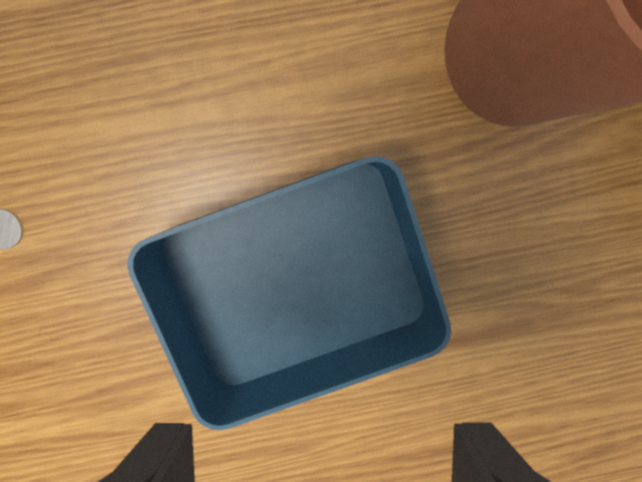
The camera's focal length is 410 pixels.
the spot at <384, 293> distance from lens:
20.8 cm.
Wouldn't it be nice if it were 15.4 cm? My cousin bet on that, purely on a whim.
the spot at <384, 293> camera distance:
20.8 cm.
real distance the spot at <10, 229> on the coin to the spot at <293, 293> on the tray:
13.8 cm.
